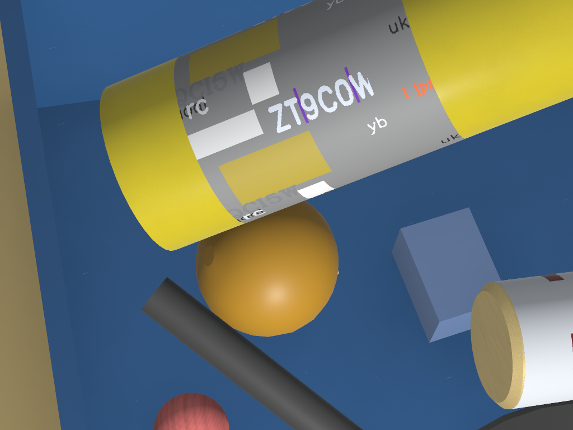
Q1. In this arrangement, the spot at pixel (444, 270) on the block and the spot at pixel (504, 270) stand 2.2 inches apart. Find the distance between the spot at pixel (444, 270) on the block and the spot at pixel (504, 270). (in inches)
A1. 2.2 inches

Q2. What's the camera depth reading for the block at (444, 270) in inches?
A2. 35 inches

